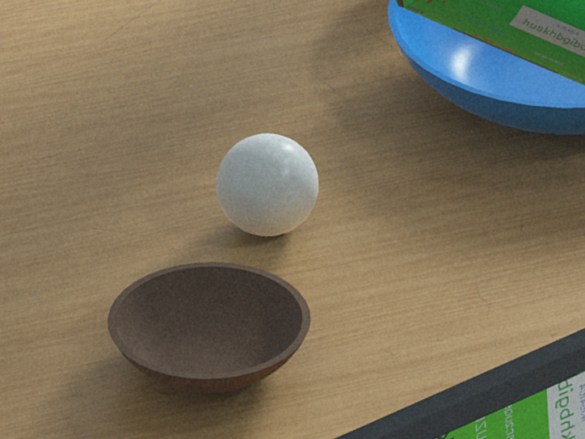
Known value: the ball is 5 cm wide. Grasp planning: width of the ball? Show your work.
Physical size ~ 5.0 cm (given)
There's nothing to calculate: the width is 5.0 cm.
